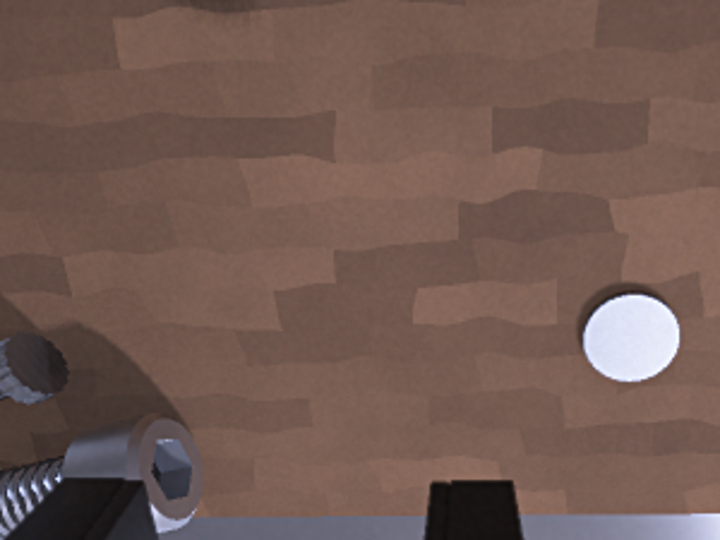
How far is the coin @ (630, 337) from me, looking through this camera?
14cm
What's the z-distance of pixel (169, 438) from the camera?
17cm
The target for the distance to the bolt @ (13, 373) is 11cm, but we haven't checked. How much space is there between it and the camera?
16cm
